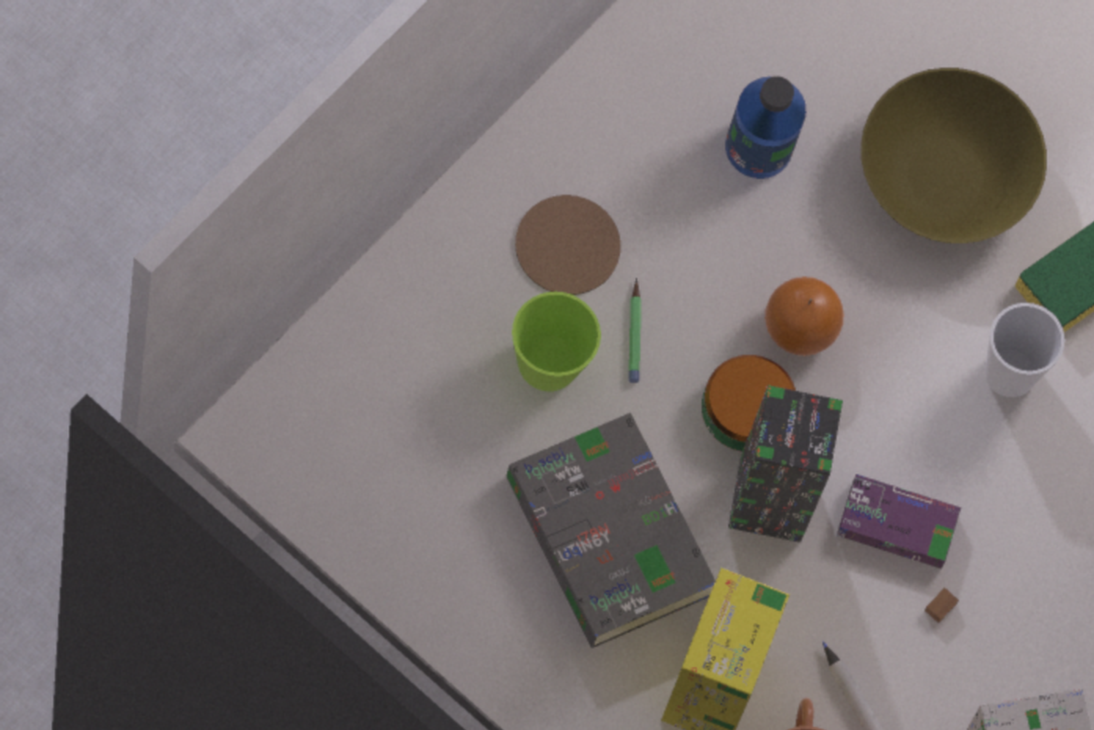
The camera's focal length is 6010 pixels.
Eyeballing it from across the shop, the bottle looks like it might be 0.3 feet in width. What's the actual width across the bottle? Around 0.2 feet.
